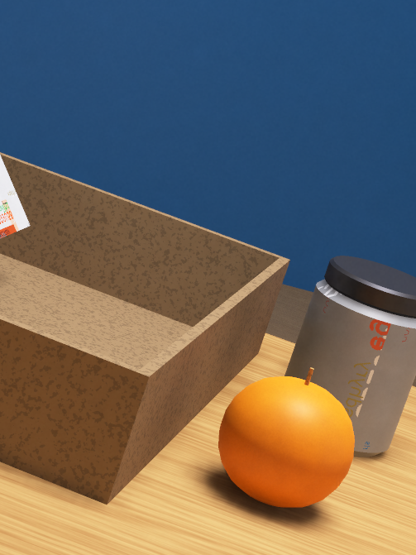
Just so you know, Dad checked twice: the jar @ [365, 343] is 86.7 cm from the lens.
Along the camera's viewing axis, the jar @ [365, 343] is 86.7 cm out.
